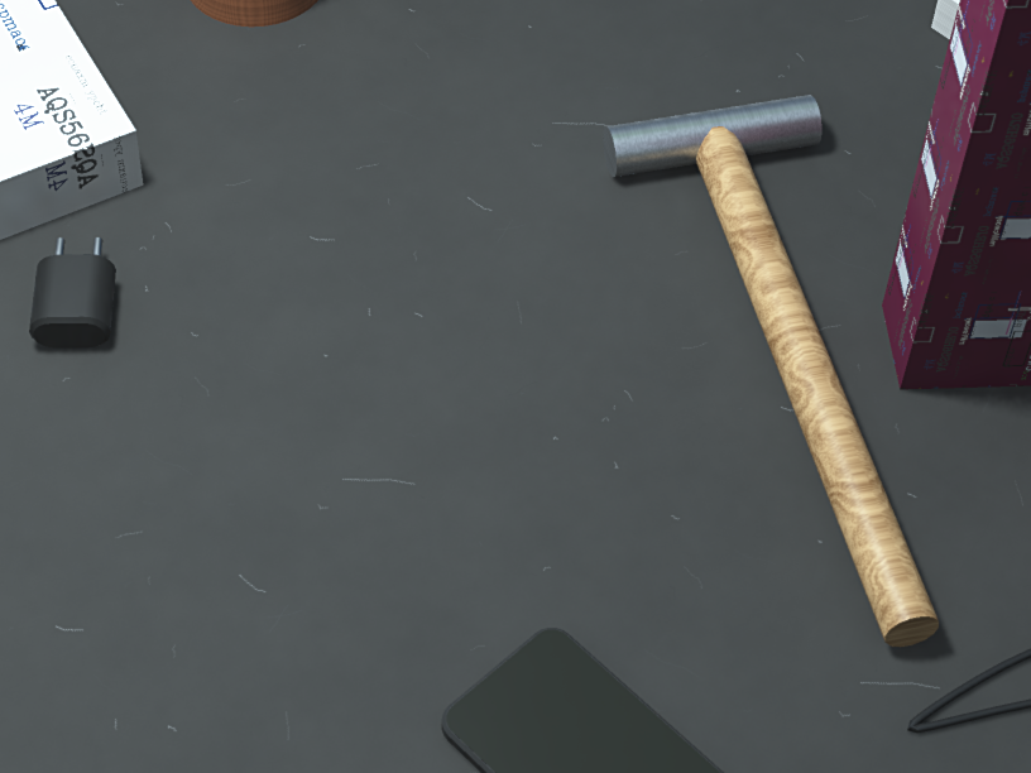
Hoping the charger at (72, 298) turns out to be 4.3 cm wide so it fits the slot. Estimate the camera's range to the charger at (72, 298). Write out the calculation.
Physical size: about 3.8 cm
Opposite edges: (34, 288), (112, 295)
Size in pixels = sqrt((112 - 34)^2 + (295 - 288)^2) = 78 px
Focal length: about 2280 px
Distance from the camera = focal length * physical size / size in pixels = 2280 * 3.8 / 78 = 111.1 cm
